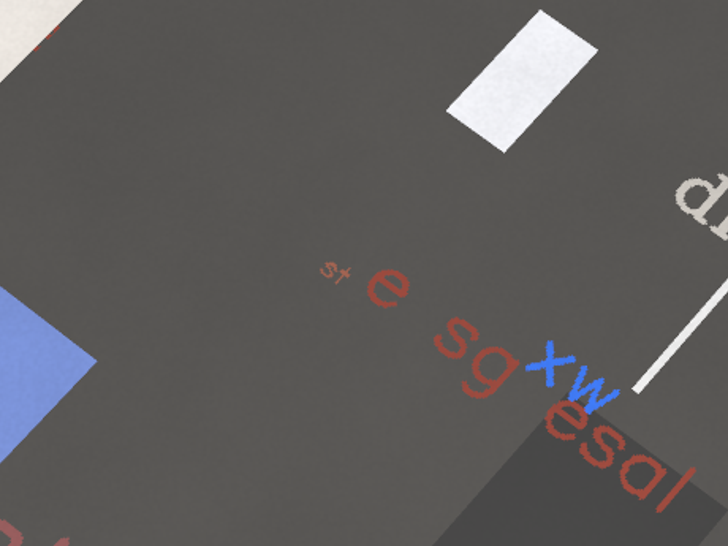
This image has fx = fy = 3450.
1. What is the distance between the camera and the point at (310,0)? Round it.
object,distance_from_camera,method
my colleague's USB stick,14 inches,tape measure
Somewhere near 20 inches.
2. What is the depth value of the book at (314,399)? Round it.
19 inches, roughly.
